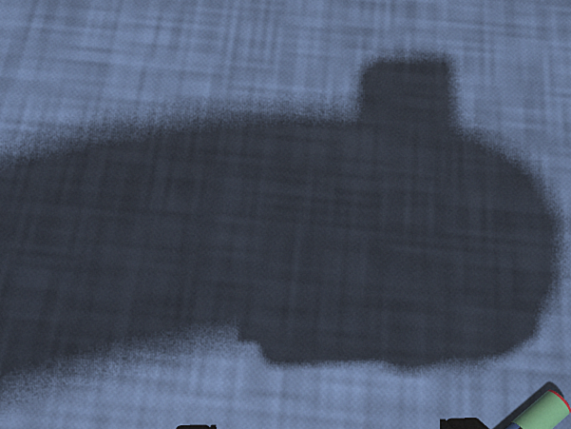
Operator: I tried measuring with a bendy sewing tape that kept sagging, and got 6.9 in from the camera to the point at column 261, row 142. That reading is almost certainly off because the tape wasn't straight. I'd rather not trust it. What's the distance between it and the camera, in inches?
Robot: around 9.8 in
